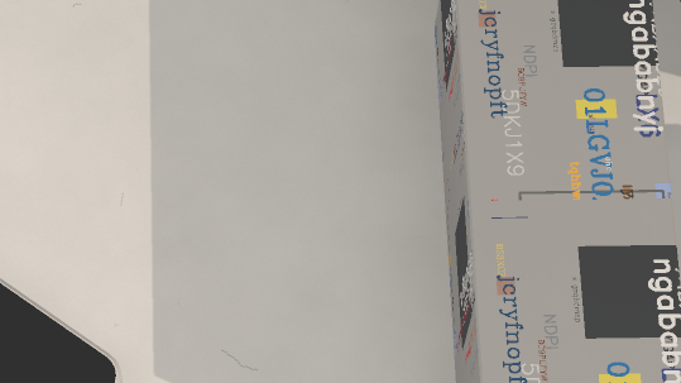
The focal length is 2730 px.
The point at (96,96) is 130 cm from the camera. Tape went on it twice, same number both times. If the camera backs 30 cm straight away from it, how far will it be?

160 cm

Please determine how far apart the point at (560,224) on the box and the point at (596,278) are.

2.9 cm

